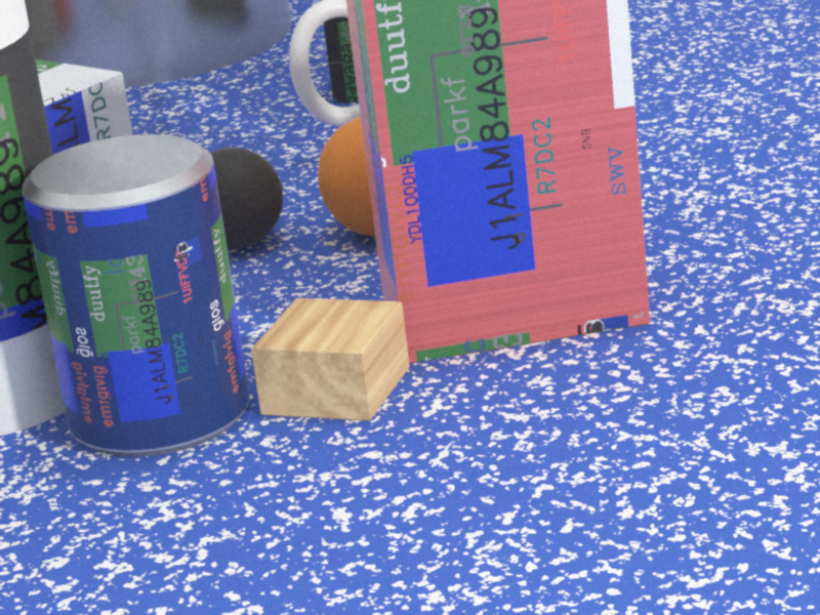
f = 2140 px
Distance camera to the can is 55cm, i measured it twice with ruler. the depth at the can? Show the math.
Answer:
Distance from the camera = 55.0 cm (your figure)
No estimate is needed, so the answer is 55.0 cm.
